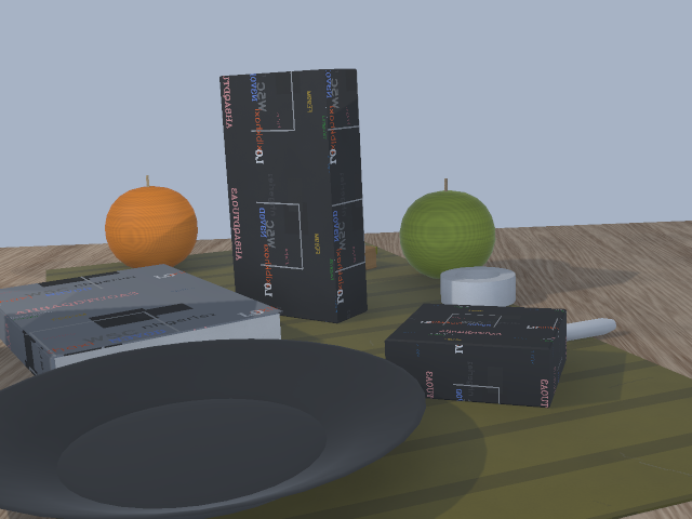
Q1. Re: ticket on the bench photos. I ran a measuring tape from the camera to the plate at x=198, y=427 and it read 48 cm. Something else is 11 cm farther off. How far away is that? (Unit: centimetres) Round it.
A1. Going by the figure you gave, it's 59 cm.

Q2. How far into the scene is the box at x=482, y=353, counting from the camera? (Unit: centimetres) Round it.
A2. The depth is 50 cm.

